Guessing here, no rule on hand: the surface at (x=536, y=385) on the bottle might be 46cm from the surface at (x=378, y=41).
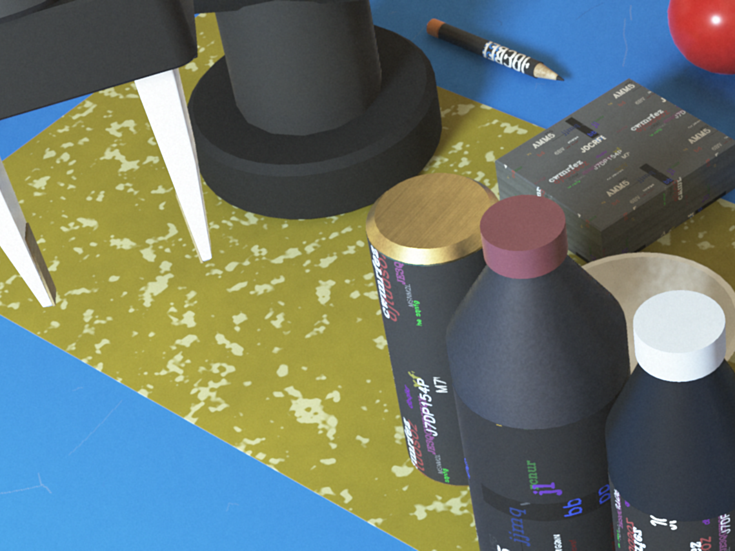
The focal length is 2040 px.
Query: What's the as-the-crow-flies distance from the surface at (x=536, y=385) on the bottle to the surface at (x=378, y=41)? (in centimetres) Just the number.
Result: 36.4
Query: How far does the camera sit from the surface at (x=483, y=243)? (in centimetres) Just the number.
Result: 71.5
